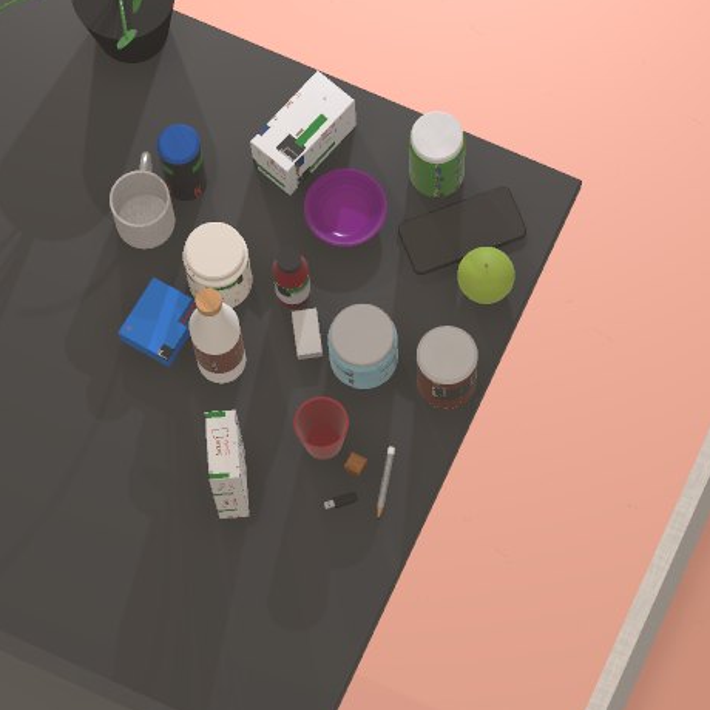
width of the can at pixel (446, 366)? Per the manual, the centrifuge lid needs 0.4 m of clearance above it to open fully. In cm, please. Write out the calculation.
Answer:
Distance ≈ 344.8 cm
Edges: (417, 367), (476, 367)
Apparent span = 476 − 417 = 59 px
Focal length ≈ 2870 px
Actual span = distance × apparent span ÷ focal length = 344.8 × 59 ÷ 2870 = 7.1 cm
